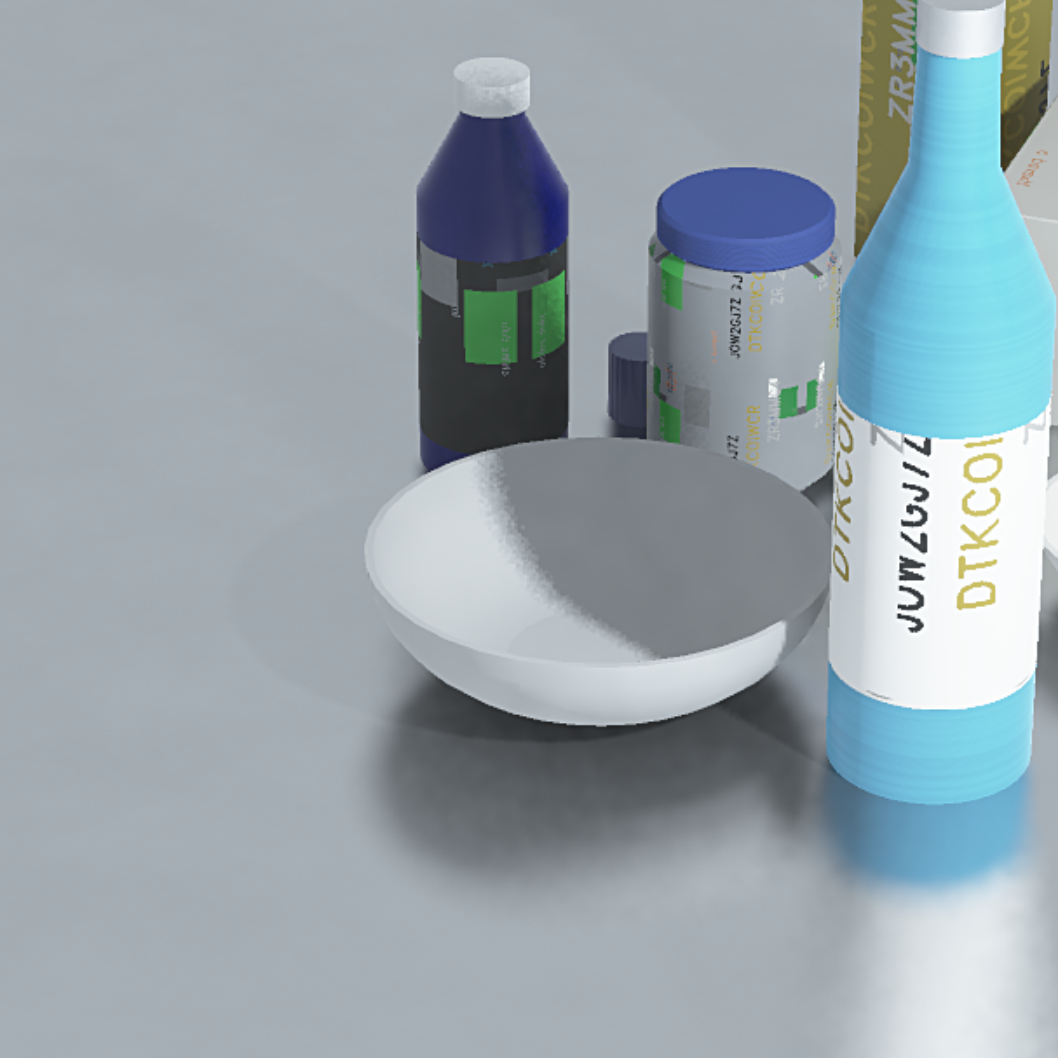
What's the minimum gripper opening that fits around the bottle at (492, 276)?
Roughly 0.06 m
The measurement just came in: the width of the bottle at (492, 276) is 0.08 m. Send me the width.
0.08 m
